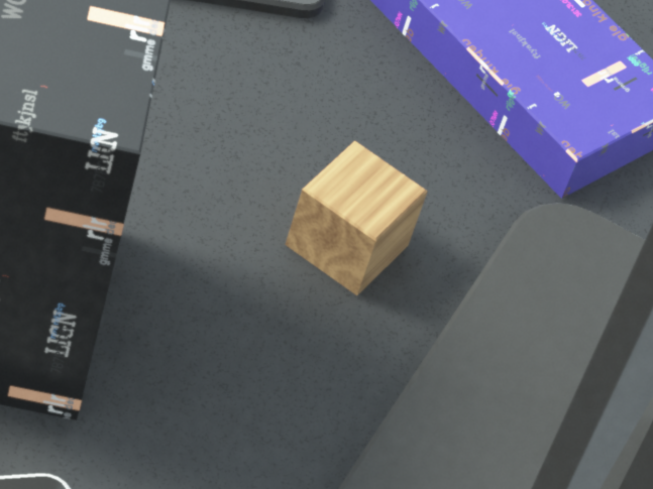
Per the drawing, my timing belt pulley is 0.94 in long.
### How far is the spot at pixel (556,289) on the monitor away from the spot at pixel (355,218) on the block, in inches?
3.6

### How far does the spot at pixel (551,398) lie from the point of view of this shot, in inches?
43.9

